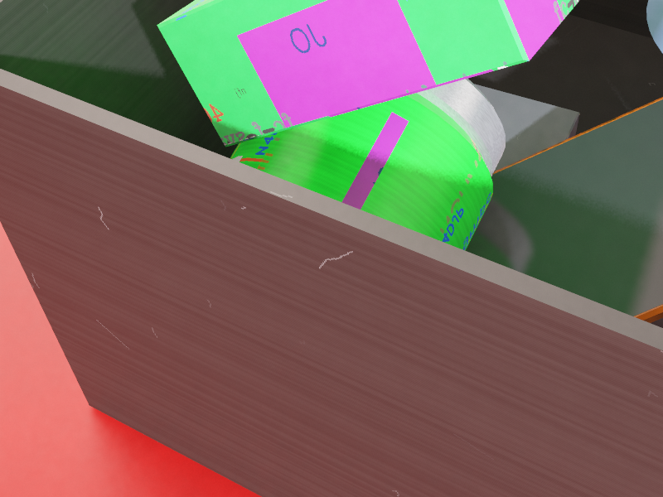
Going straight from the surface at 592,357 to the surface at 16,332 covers 273 mm.
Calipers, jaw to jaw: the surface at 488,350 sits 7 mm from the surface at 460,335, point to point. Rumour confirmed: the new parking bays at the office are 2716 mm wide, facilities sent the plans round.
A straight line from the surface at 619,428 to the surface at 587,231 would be 169 mm long.
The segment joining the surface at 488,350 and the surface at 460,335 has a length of 7 mm.
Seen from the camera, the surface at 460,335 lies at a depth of 218 mm.
